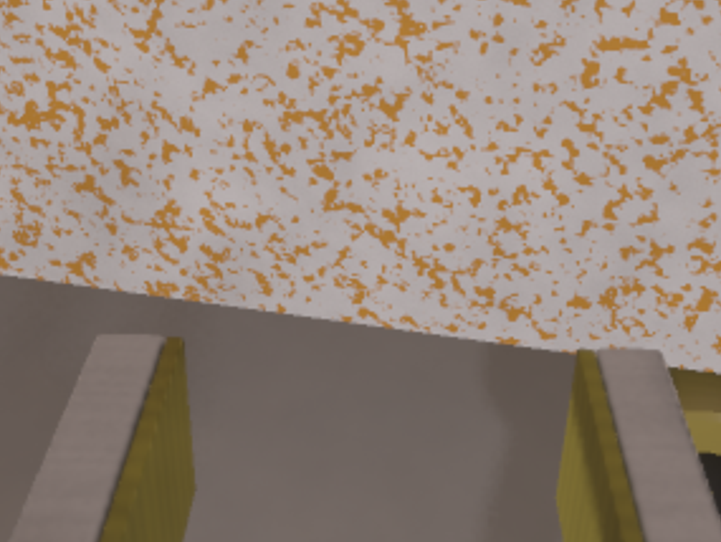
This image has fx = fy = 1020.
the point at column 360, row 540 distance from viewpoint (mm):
759
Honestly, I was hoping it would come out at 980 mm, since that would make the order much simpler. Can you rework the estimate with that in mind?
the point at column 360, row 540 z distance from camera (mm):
759
